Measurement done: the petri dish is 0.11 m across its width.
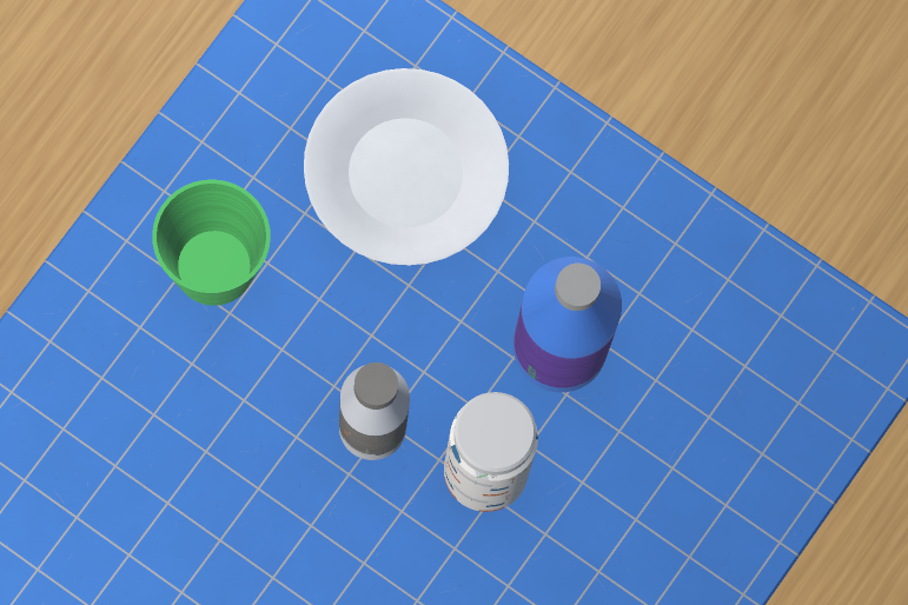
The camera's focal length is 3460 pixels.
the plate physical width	0.15 m
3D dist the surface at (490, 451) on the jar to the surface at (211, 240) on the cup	0.3 m
